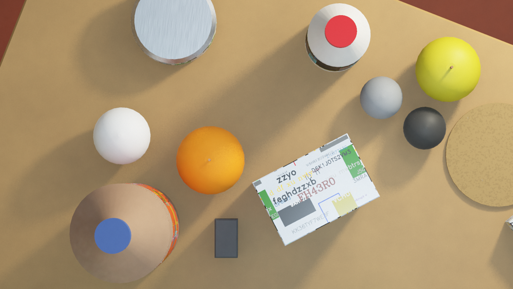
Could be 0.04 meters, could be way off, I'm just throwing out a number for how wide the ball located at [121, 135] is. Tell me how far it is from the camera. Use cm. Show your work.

Actual span ~ 5.6 cm
Edges: (94, 127), (148, 145)
Span in the image = sqrt((148 - 94)**2 + (145 - 127)**2) = 57 px
Focal length ~ 1850 px
Distance from the camera = focal length * actual span / span in the image = 1850 * 5.6 / 57 = 181.8 cm
